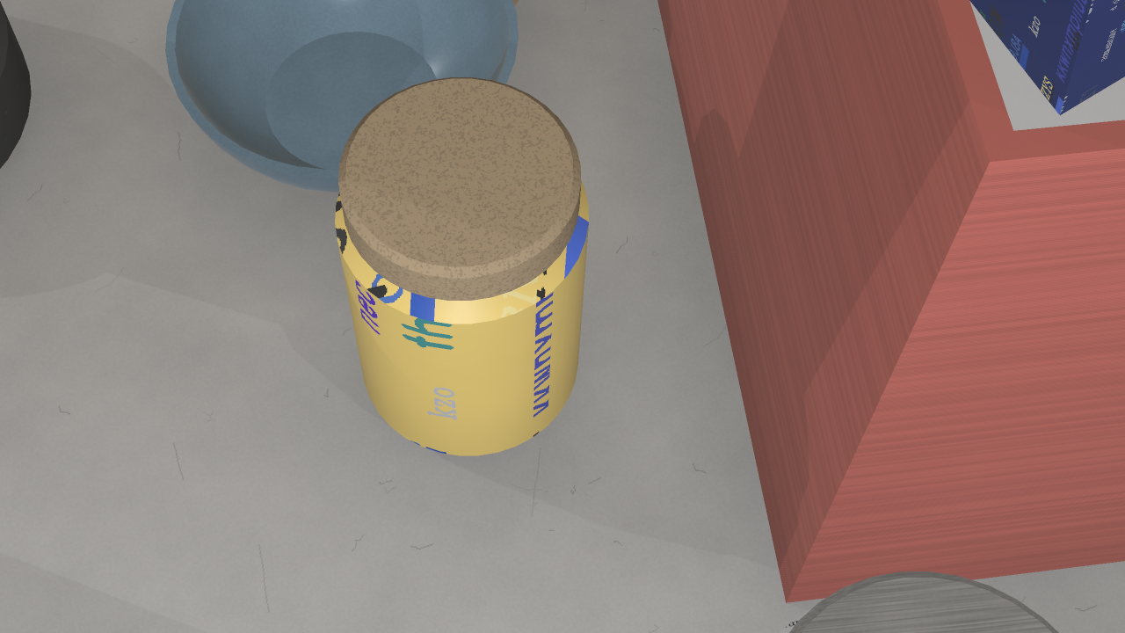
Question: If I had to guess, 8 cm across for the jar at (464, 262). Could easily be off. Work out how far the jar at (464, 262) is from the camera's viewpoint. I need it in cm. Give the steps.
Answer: Physical span ≈ 6.2 cm
Edges: (342, 266), (584, 266)
Apparent span = 584 − 342 = 242 px
Focal length ≈ 1560 px
Distance = focal length × physical span / apparent span = 1560 × 6.2 / 242 = 40.0 cm
